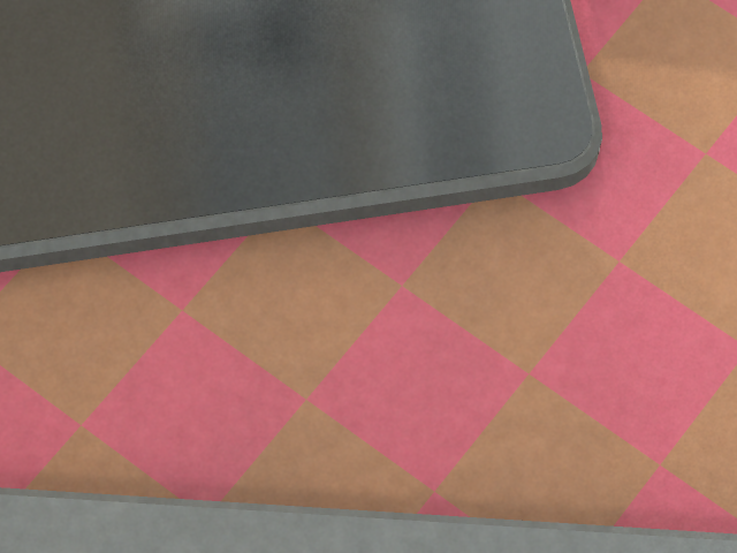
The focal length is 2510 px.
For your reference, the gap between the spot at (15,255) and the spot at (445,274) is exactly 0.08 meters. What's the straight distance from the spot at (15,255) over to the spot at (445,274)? 0.08 meters.
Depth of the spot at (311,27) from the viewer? 0.48 meters.
